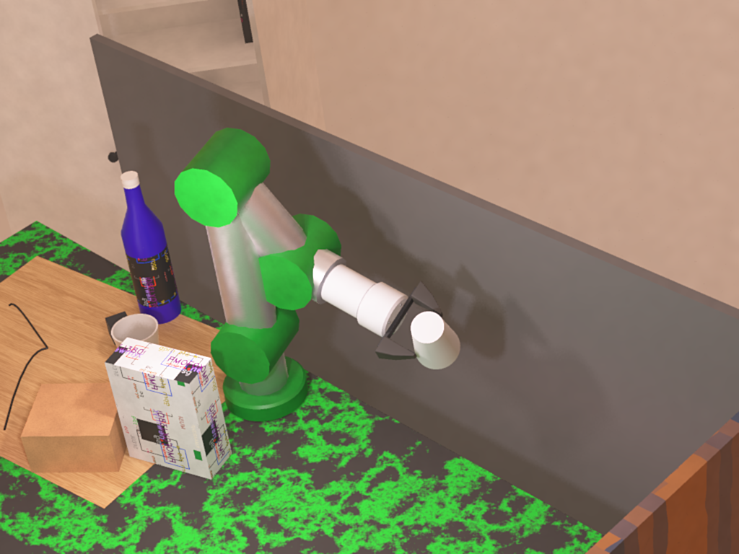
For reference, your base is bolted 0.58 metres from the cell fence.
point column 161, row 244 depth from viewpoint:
3.05 metres
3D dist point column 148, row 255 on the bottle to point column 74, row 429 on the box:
0.39 metres
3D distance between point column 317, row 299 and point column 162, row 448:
0.35 metres
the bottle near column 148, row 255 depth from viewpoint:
3.04 metres
